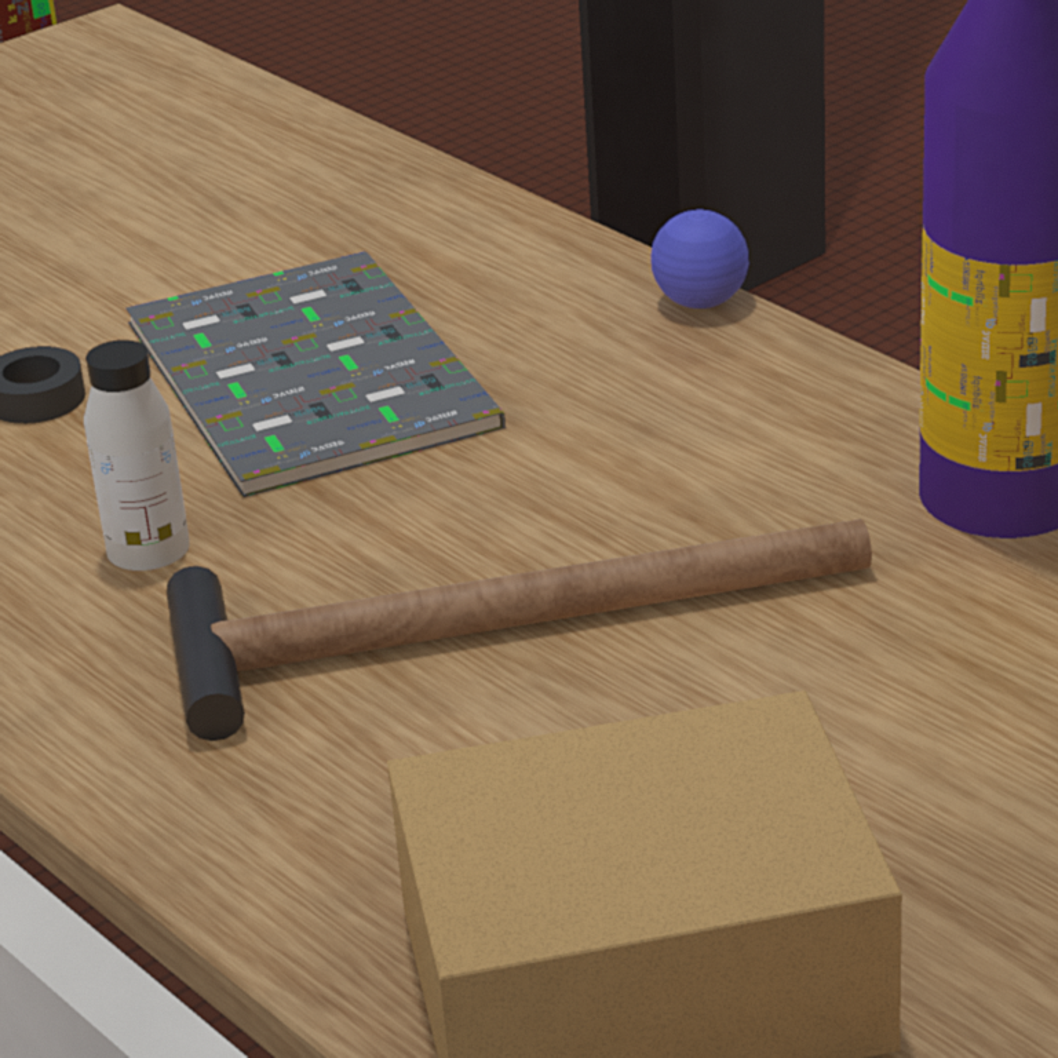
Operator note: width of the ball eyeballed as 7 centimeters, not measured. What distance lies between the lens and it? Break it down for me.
True size ≈ 5.5 cm
Edge pixels: (652, 259), (747, 259)
Size in the image = 747 - 652 = 95 px
Focal length ≈ 2750 px
Depth = focal length · true size / size in the image = 2750 · 5.5 / 95 = 159.2 cm
